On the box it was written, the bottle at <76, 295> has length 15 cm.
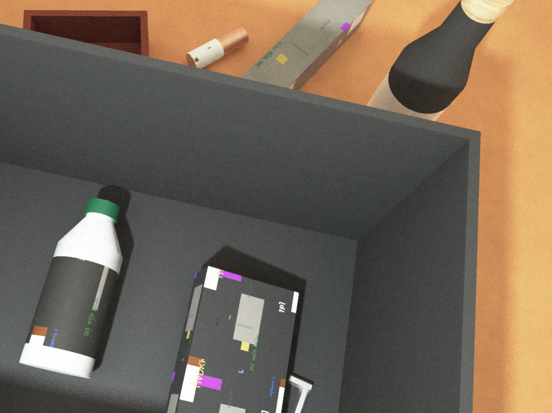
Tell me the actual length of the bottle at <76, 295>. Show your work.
Physical size ≈ 15.0 cm (your figure)
So the length is 15.0 cm.
